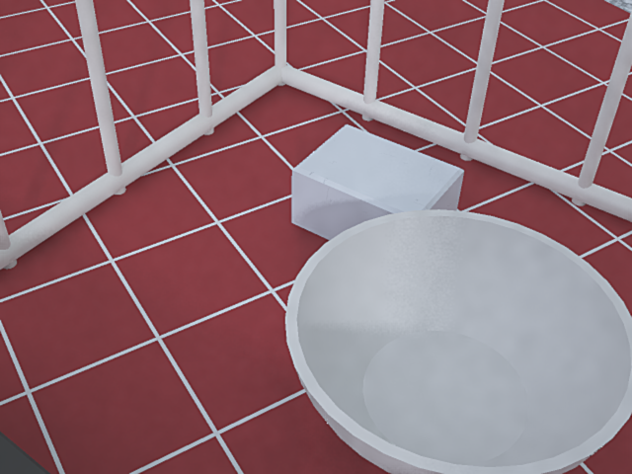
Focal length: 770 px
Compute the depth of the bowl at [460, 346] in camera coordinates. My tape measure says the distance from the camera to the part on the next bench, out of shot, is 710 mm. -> 234 mm
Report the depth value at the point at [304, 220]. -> 275 mm
